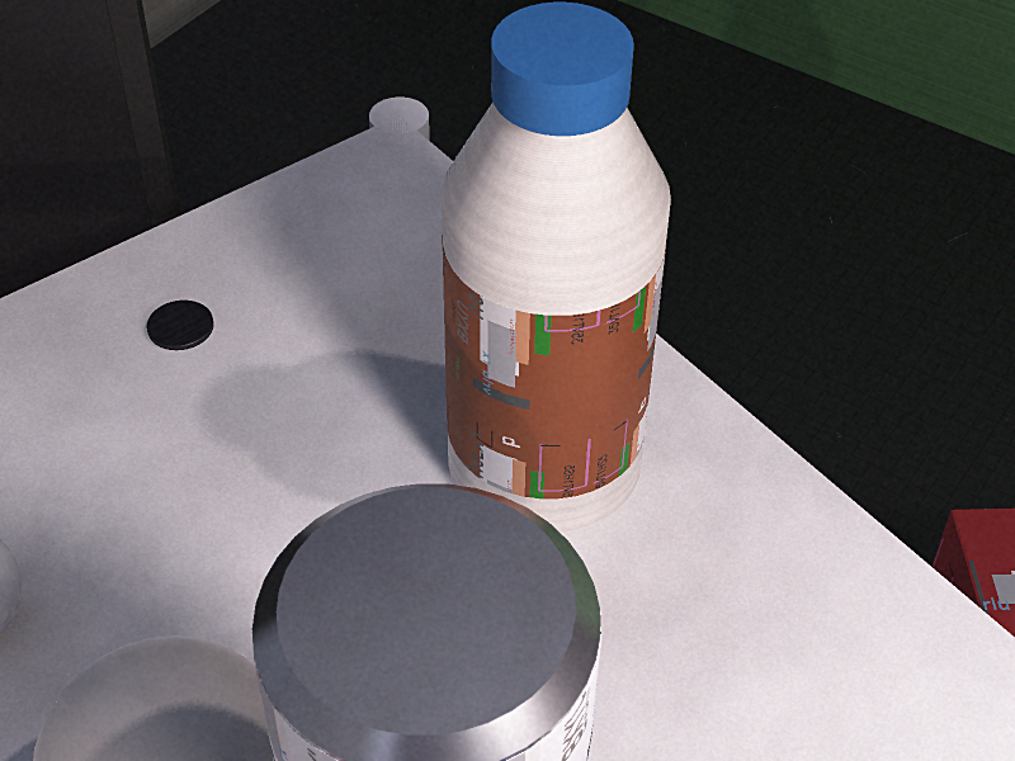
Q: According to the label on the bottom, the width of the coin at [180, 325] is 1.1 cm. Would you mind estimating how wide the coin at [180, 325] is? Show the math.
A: True size ≈ 1.1 cm (as stated)
So the width is 1.1 cm.
